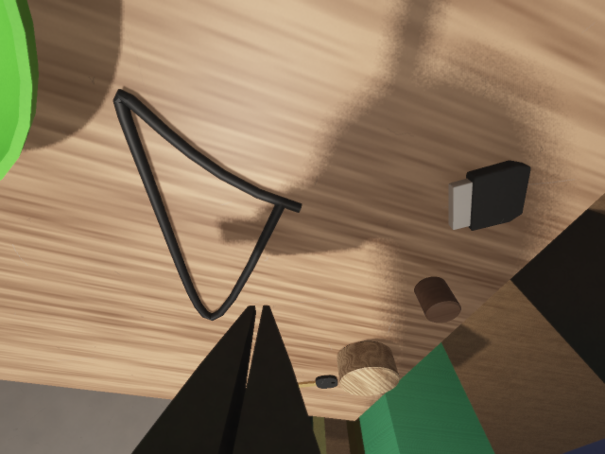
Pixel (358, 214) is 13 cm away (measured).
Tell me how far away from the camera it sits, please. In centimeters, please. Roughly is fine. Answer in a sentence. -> In camera coordinates, pixel (358, 214) has a depth of 13 cm.
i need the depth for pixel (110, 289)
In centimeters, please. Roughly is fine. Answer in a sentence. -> Measured from the camera, pixel (110, 289) is 16 cm away.
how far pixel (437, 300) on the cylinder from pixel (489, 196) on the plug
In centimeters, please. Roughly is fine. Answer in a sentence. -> Taking depth into account, pixel (437, 300) on the cylinder and pixel (489, 196) on the plug are 6 cm apart.
